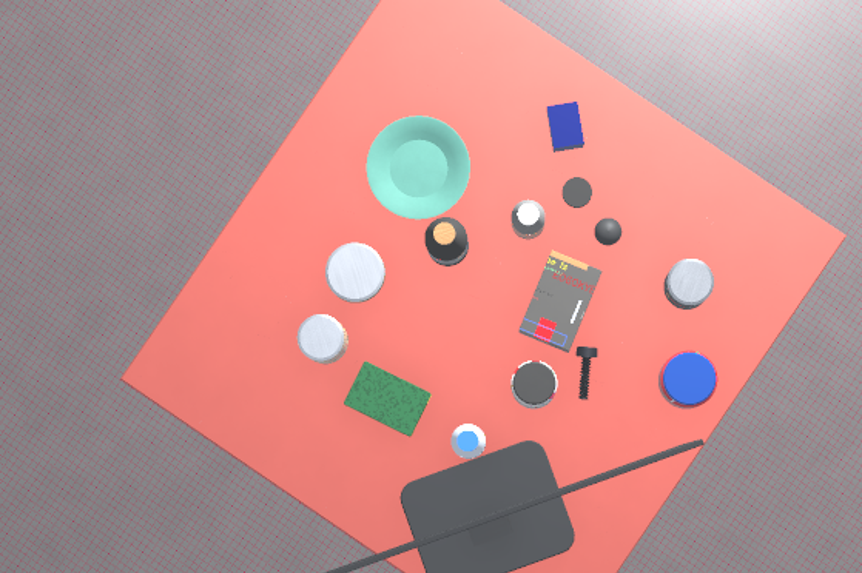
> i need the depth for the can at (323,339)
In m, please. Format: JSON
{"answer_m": 4.66}
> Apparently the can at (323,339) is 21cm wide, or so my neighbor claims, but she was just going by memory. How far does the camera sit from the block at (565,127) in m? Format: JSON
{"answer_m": 4.73}
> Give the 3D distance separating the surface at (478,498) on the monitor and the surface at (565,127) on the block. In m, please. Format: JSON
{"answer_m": 0.55}
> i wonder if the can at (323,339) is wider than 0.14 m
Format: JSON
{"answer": false}
